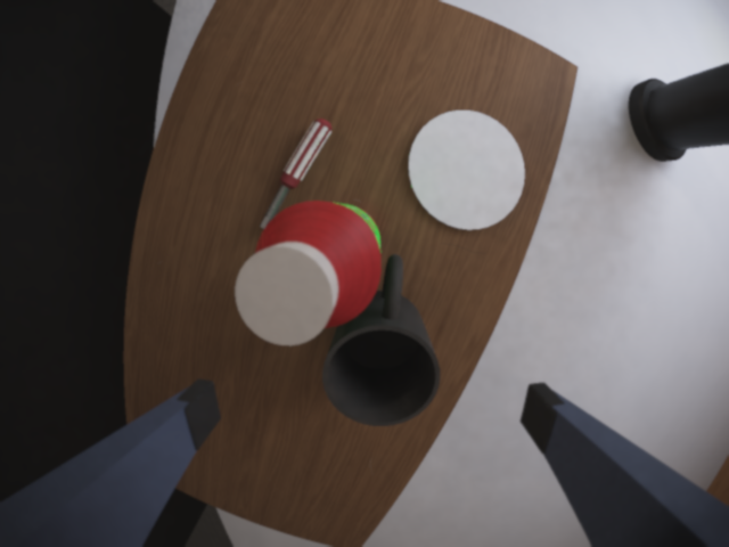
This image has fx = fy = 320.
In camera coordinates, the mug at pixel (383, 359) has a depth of 11 inches.
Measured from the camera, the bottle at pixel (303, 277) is 4 inches away.
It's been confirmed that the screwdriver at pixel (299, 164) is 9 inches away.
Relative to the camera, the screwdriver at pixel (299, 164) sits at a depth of 9 inches.
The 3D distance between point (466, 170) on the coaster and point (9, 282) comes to 24 inches.
